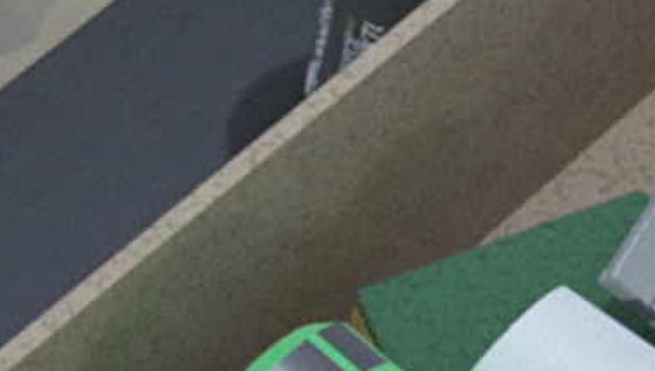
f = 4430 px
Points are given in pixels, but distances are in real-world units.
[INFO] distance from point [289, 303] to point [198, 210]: 0.1 m
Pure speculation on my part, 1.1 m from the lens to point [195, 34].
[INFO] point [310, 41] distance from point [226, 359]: 0.2 m
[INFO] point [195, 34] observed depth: 1.6 m
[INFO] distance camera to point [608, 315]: 1.4 m
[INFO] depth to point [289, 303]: 1.4 m
